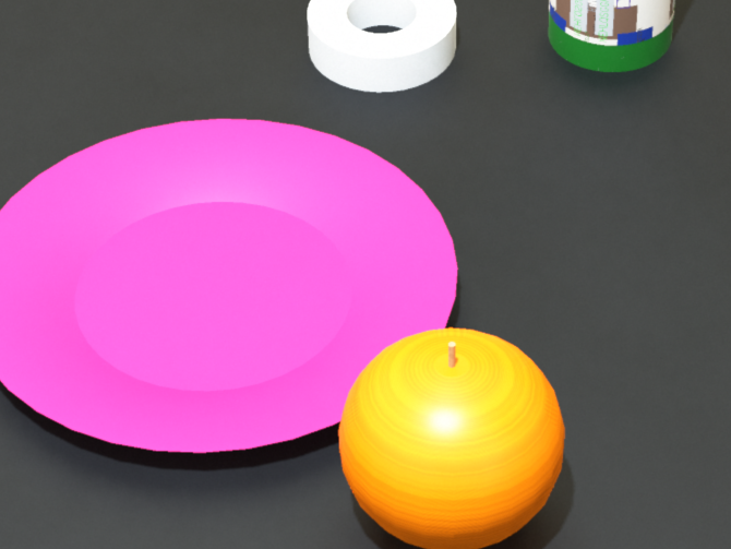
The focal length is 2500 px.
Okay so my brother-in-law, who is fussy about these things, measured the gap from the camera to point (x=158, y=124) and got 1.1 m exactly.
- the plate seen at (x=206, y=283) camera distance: 1.02 m.
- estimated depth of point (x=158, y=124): 1.1 m.
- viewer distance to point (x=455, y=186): 1.07 m.
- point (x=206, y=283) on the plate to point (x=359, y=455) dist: 0.16 m.
